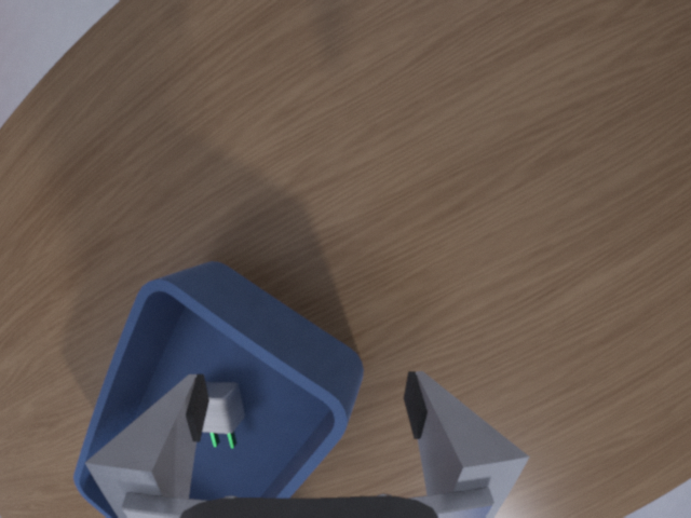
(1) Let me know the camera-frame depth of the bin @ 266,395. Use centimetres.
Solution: 25 cm
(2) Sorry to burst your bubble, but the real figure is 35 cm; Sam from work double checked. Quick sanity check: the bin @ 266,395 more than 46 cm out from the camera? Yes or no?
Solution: no
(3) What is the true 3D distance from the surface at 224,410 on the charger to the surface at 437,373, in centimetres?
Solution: 18 cm
